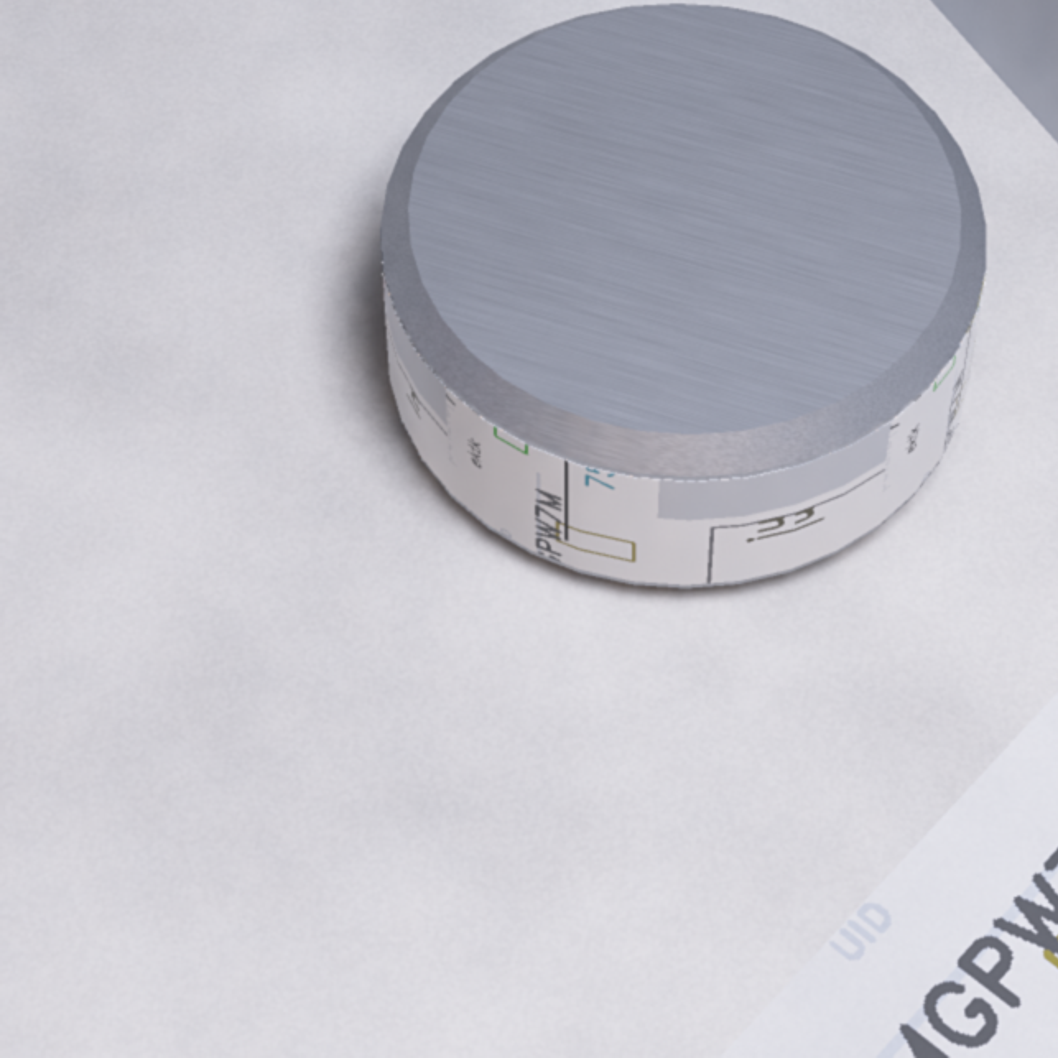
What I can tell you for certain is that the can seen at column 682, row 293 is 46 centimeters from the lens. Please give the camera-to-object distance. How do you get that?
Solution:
Distance from the camera = 46.0 cm (your figure)
So the depth is 46.0 cm.
